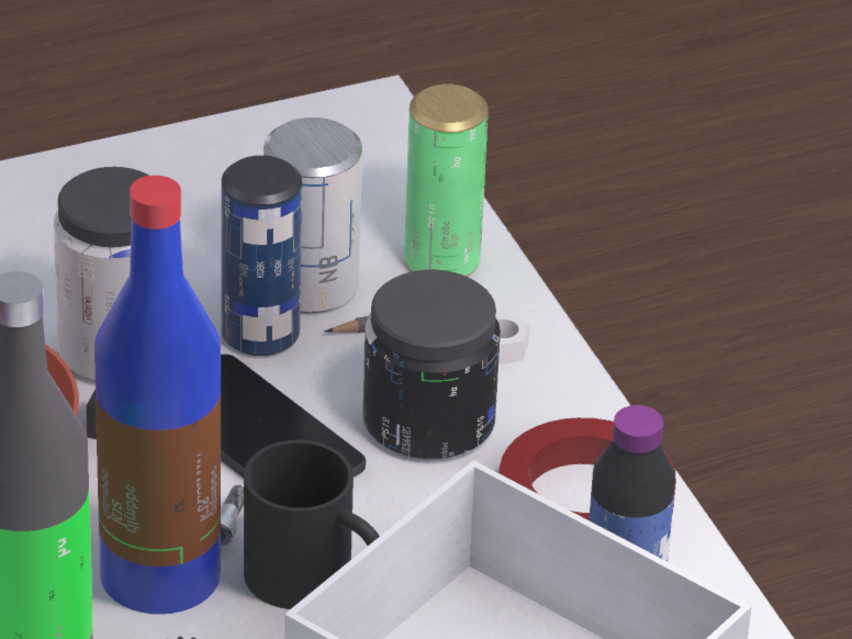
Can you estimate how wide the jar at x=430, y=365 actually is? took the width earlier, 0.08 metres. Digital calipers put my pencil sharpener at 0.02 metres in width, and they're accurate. 0.08 metres
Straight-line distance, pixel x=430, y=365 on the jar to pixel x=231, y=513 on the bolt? 0.15 metres
